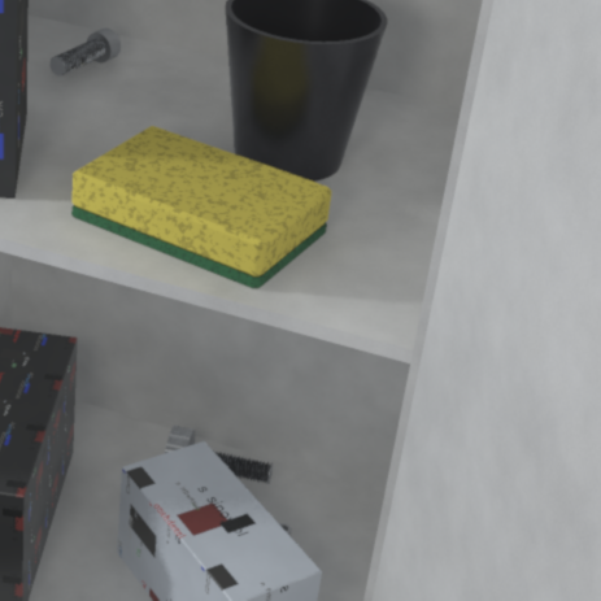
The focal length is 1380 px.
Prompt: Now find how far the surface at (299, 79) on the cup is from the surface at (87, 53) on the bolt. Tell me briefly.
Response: ~7 inches

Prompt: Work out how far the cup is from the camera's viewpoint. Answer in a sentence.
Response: I'd estimate 26 inches.

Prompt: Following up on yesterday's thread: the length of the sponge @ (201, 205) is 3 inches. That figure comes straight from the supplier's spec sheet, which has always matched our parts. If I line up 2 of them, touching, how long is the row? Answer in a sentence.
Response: That would be 6 inches.

